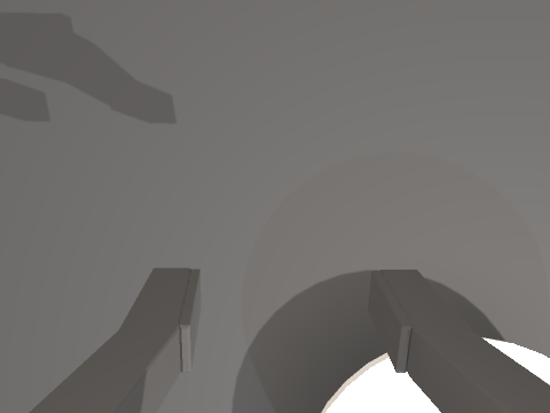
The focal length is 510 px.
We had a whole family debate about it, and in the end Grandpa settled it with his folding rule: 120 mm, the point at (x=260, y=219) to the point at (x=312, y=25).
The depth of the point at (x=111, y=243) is 303 mm.
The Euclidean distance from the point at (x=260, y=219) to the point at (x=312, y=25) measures 120 mm.
